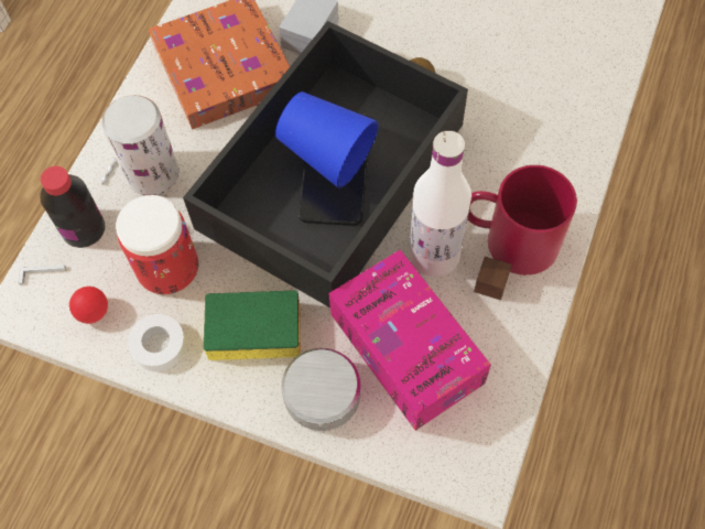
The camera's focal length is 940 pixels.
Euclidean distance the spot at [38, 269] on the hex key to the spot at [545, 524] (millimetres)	1209
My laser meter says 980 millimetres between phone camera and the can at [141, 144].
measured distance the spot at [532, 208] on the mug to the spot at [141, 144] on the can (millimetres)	428
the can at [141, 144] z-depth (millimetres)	980
